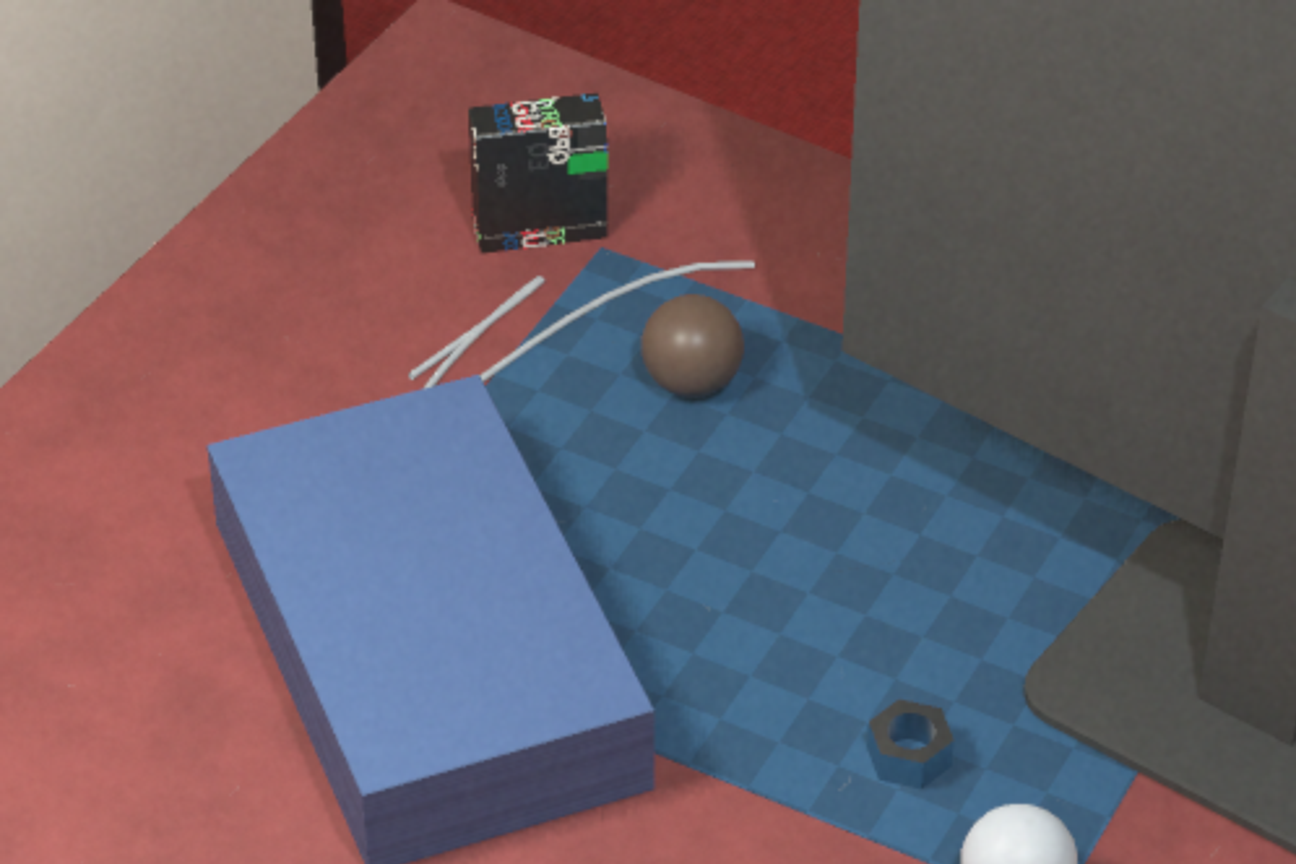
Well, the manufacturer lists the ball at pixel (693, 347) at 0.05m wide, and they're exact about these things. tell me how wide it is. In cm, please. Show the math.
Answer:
Physical size ≈ 5.0 cm (given)
Answer: 5.0 cm
